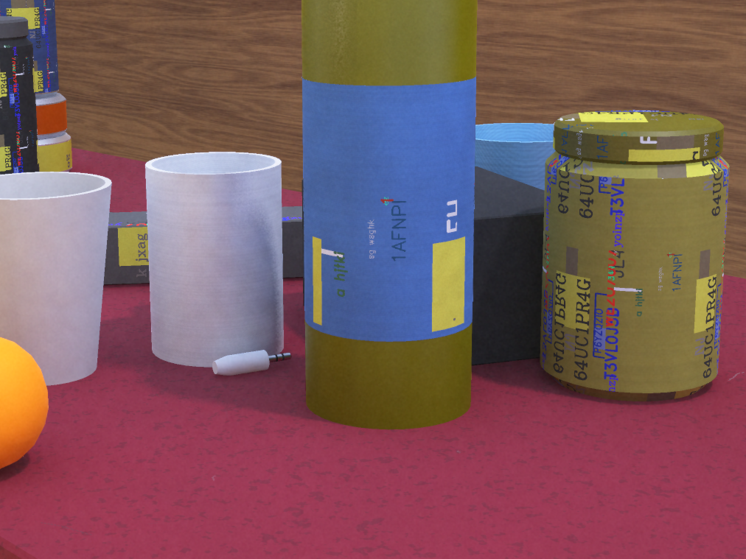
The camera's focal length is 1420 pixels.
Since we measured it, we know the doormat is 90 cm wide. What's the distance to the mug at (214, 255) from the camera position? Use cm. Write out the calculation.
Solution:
Actual size ≈ 6.7 cm
Endpoints: (149, 261), (282, 257)
Apparent size = √((282 − 149)² + (261 − 257)²) = 133 px
Distance = focal length × actual size / apparent size = 1420 × 6.7 / 133 = 71.5 cm
